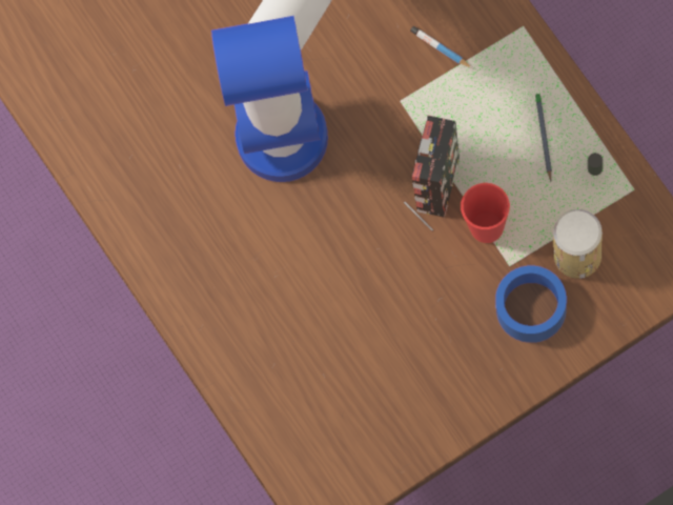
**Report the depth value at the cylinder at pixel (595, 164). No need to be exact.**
around 5.3 metres

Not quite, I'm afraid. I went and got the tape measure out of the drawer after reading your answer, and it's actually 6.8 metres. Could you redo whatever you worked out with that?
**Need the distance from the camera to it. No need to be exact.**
6.8 metres

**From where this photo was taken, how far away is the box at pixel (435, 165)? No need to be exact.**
around 6.6 metres

